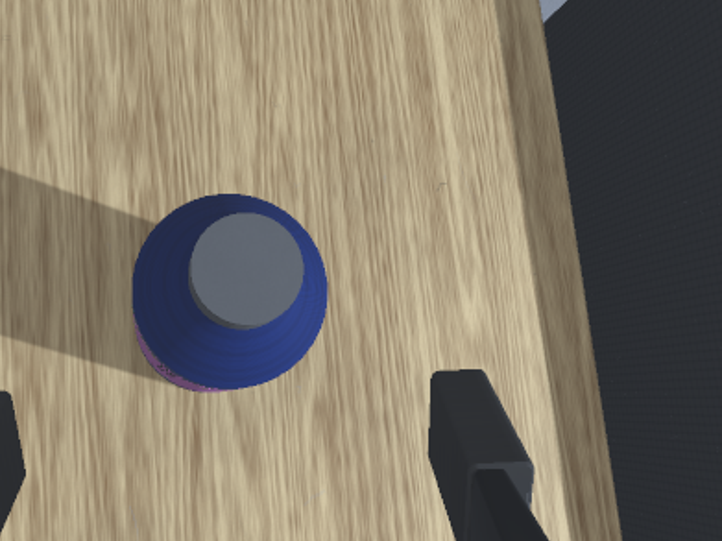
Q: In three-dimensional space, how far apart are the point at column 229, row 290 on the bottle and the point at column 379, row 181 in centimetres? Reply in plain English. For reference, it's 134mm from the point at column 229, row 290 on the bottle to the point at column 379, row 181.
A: I get 13.4 centimeters.
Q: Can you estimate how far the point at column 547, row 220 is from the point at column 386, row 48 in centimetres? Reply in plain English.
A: I get 8.9 centimeters.
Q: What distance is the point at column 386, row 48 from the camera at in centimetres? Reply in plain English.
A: The depth is 29.7 centimeters.
